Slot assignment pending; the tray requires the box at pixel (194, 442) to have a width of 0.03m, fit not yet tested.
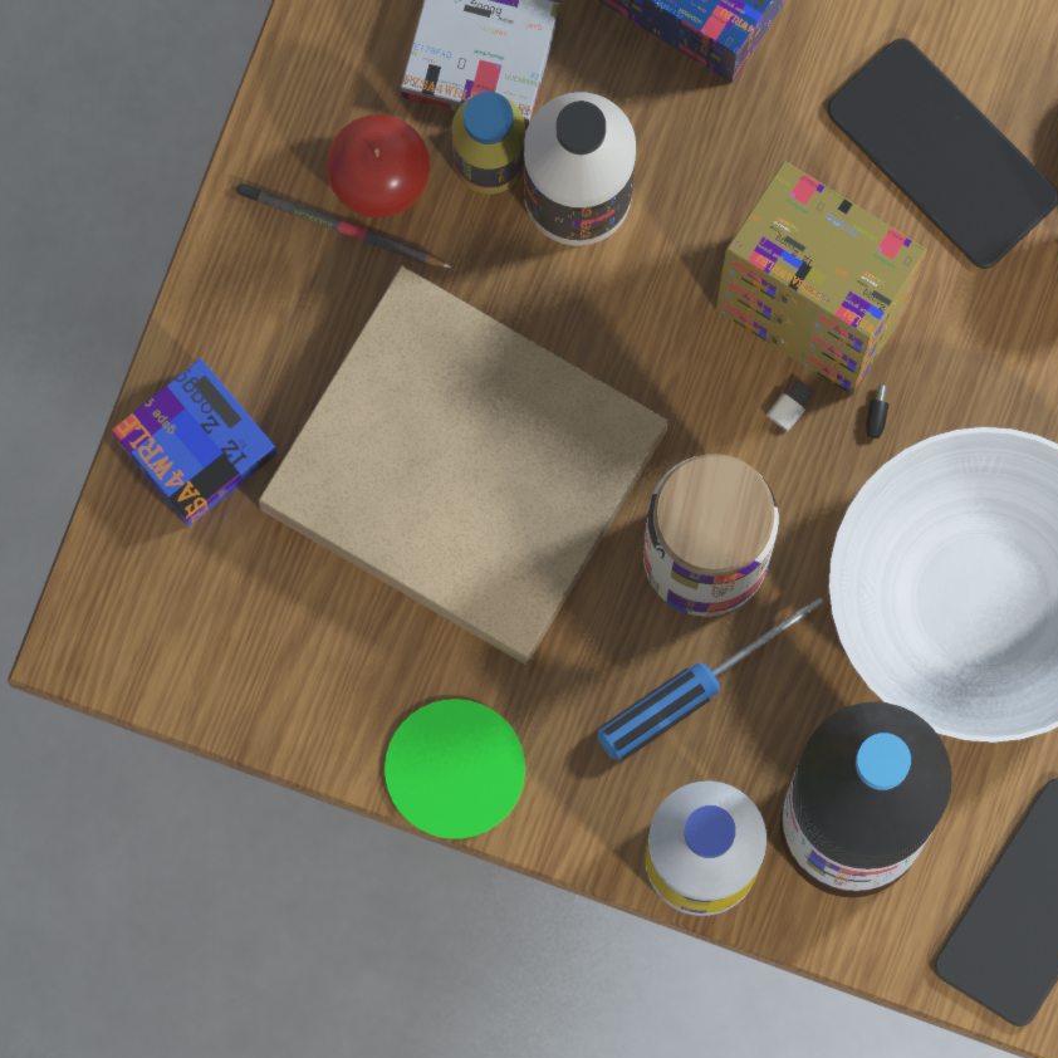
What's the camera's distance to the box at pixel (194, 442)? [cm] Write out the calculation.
Actual size ≈ 7.1 cm
Edge pixels: (149, 479), (239, 405)
Apparent size = √((239 - 149)² + (479 - 405)²) = 117 px
Focal length ≈ 5680 px
Distance = focal length × actual size / apparent size = 5680 × 7.1 / 117 = 344.7 cm
